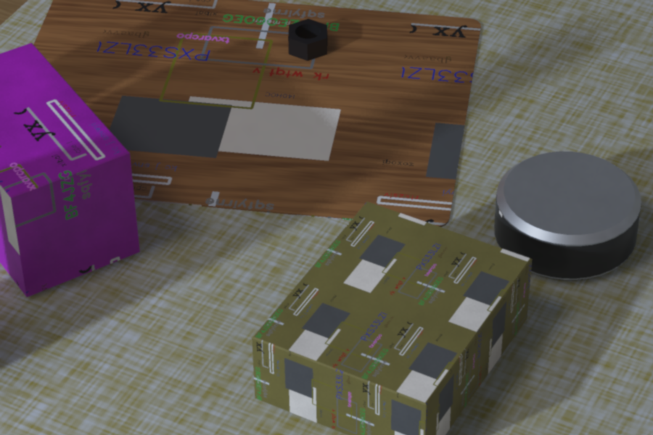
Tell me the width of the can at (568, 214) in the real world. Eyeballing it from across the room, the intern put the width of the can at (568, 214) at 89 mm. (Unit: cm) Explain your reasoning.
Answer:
Depth ≈ 113.9 cm
Endpoints: (495, 208), (637, 222)
Span in pixels = √((637 - 495)² + (222 - 208)²) = 143 px
Focal length ≈ 1960 px
Real span = depth × span in pixels / focal length = 113.9 × 143 / 1960 = 8.3 cm
